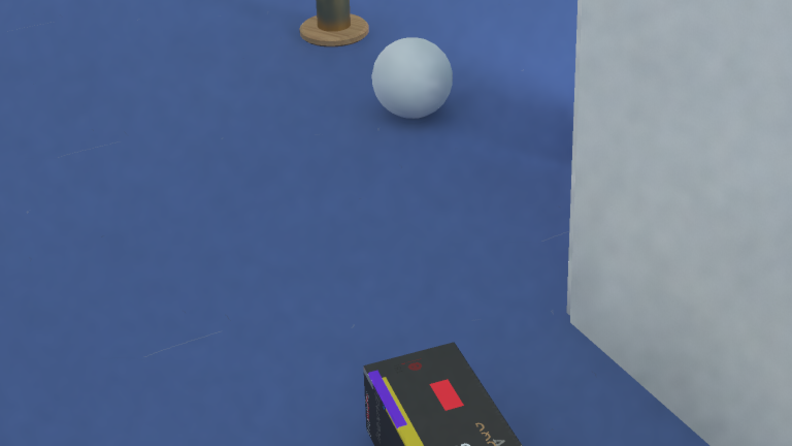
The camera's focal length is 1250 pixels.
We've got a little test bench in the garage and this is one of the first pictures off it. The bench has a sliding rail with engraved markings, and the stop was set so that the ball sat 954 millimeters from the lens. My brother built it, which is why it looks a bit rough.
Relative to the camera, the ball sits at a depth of 954 millimeters.
